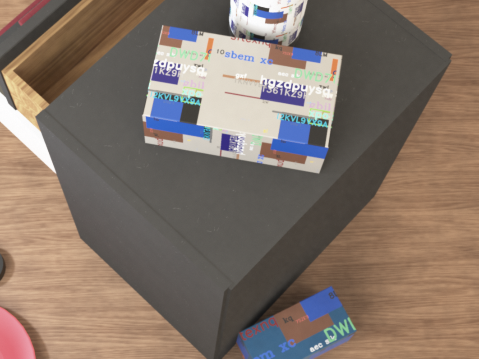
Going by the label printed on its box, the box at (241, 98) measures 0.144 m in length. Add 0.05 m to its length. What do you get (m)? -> 0.194 m.
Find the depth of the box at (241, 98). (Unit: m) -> 0.731 m.
